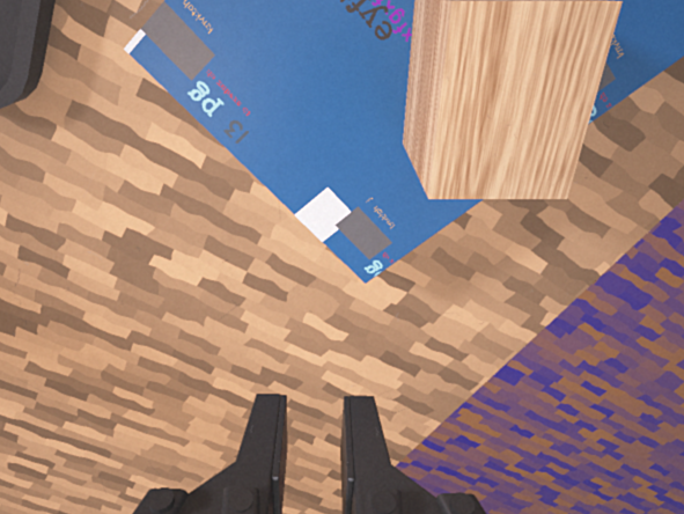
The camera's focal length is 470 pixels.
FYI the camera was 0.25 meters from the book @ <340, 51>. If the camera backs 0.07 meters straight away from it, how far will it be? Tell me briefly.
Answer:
Going by the figure you gave, it's 0.32 meters.
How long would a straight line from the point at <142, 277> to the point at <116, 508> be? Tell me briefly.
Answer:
0.323 meters
